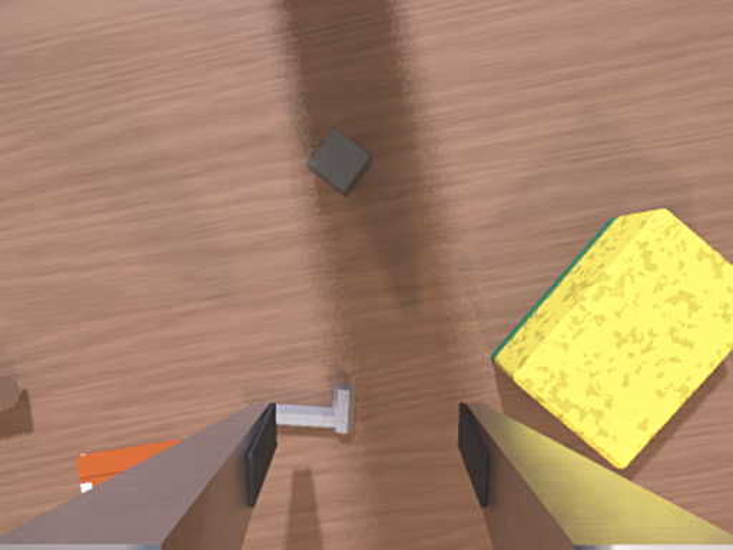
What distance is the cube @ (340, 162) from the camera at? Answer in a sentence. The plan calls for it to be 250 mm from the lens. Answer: Measured from the camera, the cube @ (340, 162) is 181 mm away.
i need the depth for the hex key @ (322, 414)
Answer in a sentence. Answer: The distance from the camera to the hex key @ (322, 414) is 197 mm.
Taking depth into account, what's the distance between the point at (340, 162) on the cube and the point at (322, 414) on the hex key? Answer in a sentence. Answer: A string stretched from the point at (340, 162) on the cube to the point at (322, 414) on the hex key would measure 111 mm.
